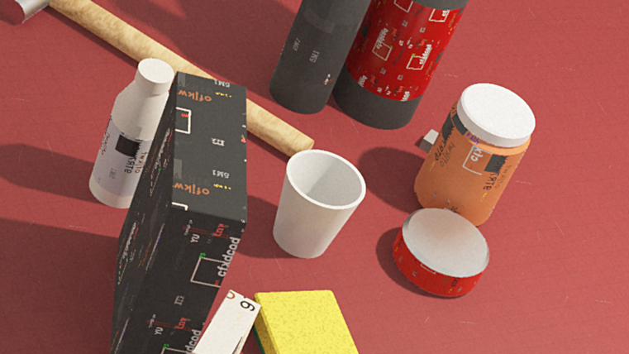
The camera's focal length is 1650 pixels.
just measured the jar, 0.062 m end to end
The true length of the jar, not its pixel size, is 0.062 m.
